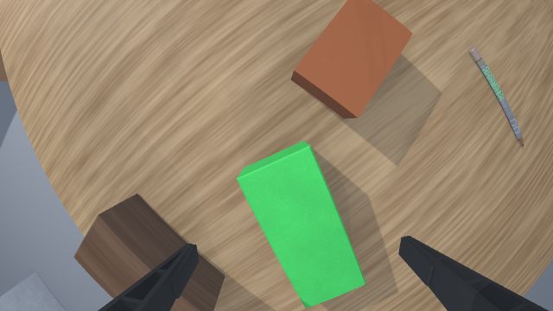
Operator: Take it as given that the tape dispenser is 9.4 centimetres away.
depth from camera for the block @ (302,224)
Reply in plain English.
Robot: I'd say 12.3 centimetres.
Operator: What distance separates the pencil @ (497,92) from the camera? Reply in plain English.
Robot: About 14 centimetres.
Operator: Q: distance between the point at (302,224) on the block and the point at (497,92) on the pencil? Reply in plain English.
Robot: My estimate is 18.3 centimetres.
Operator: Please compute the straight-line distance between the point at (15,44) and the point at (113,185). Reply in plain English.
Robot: 20.6 centimetres or so.
